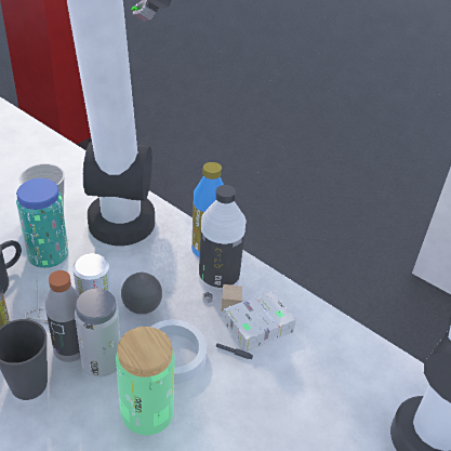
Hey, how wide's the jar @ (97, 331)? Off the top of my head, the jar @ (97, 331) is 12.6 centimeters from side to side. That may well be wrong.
5.6 centimeters
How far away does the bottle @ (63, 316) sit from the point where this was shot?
82.8 centimeters
